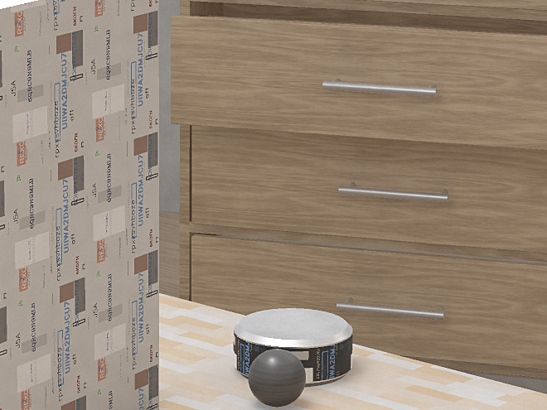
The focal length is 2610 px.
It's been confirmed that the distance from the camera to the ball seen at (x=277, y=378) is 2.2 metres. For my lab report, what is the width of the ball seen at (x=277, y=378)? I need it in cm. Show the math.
Distance ≈ 220.0 cm, as given
Opposite edges: (256, 357), (297, 398)
Span in pixels = √((297 - 256)² + (398 - 357)²) = 58 px
True span = distance · span in pixels / focal length = 220.0 · 58 / 2610 = 4.9 cm
